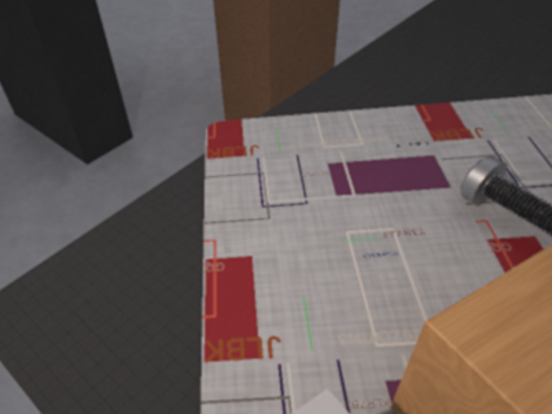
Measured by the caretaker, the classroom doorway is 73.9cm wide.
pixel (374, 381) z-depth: 23.2cm
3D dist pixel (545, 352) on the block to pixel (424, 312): 10cm
